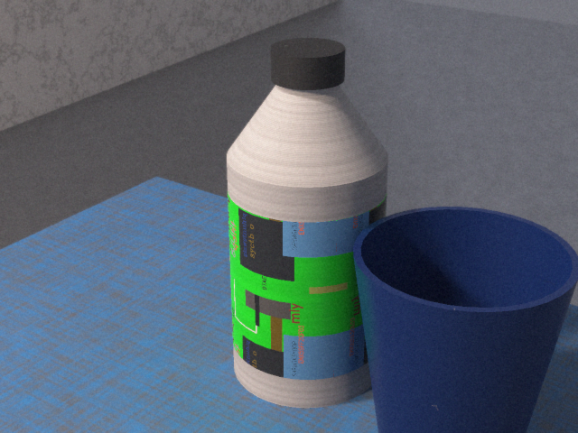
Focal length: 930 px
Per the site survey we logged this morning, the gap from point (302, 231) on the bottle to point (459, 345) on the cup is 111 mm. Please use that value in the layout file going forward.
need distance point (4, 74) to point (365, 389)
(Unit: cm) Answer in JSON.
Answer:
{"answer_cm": 433.5}
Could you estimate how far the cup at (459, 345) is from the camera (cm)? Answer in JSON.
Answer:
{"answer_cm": 45.1}
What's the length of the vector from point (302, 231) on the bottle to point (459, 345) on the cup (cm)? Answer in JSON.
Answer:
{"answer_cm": 11.1}
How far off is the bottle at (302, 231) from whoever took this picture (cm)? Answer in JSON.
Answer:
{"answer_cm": 51.1}
